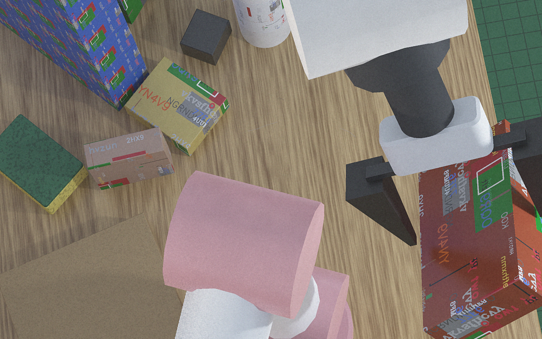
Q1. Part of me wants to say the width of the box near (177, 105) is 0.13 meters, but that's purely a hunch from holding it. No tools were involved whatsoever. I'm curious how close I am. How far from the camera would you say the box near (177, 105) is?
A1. about 1.6 meters

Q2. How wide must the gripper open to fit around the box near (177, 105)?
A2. about 0.09 meters

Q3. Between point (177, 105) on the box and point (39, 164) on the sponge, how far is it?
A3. about 0.16 meters

